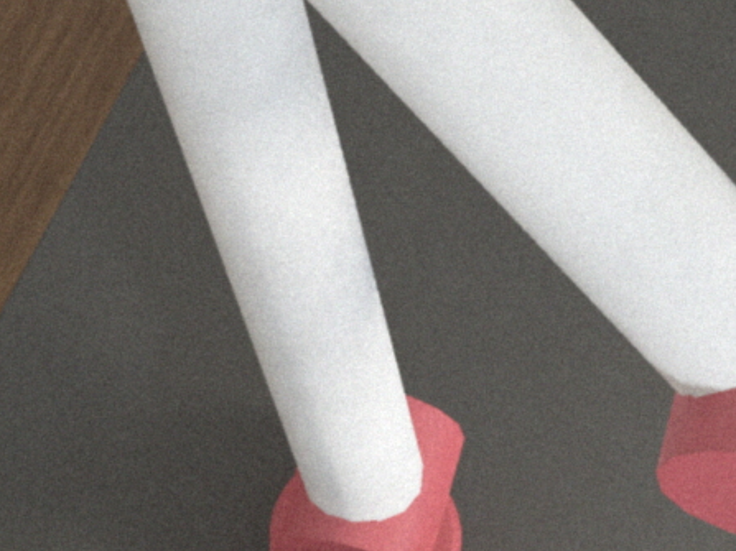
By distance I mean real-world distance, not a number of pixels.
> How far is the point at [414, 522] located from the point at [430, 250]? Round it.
About 9 in.
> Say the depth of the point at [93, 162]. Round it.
About 55 in.
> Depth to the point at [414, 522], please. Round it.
About 47 in.
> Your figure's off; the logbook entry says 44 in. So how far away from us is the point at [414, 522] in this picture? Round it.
44 in.
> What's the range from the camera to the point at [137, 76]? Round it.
About 52 in.
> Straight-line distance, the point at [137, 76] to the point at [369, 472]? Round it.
About 13 in.
